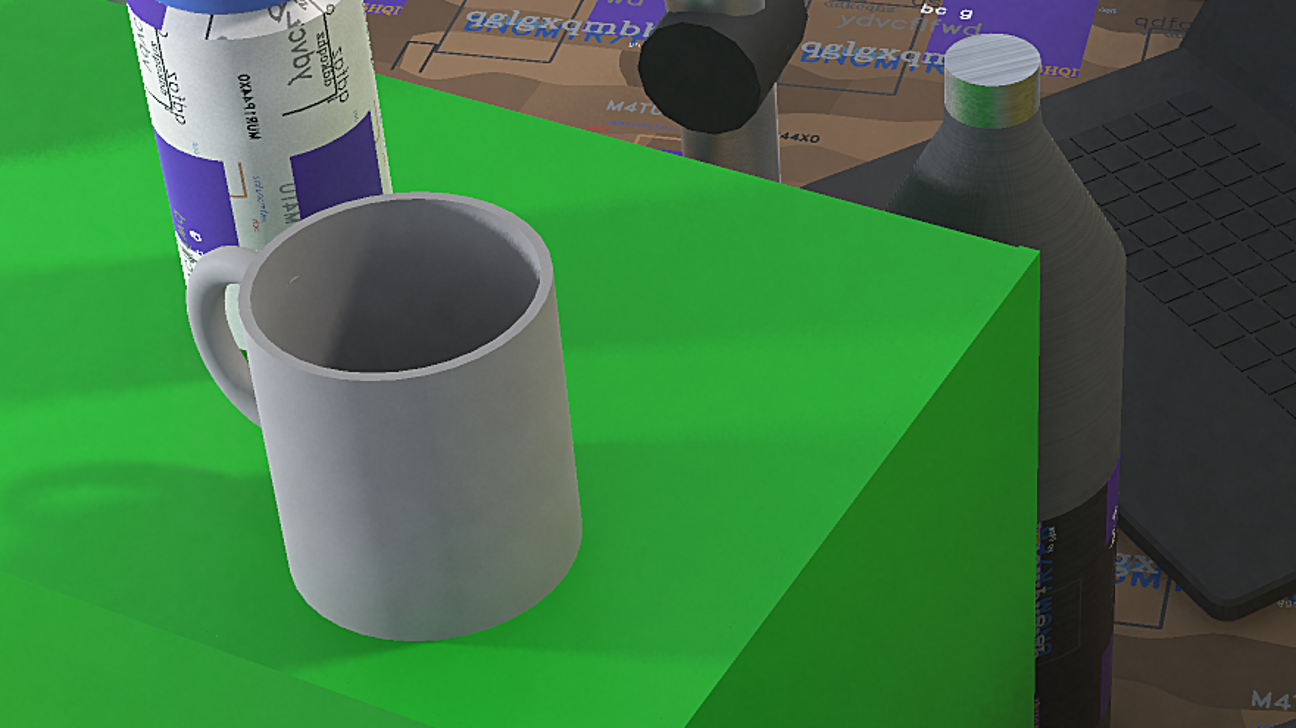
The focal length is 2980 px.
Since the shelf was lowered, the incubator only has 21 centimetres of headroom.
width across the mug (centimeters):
7.7
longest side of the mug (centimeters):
11.5
